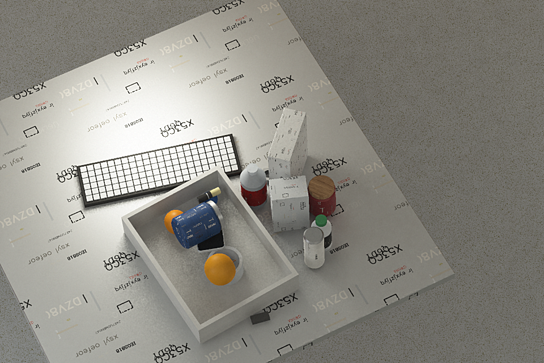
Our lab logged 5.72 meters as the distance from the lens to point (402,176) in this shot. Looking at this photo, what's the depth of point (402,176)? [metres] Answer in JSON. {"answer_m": 5.72}
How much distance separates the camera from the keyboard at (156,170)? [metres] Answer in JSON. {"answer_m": 4.99}
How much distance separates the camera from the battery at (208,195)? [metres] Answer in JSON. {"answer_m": 4.89}
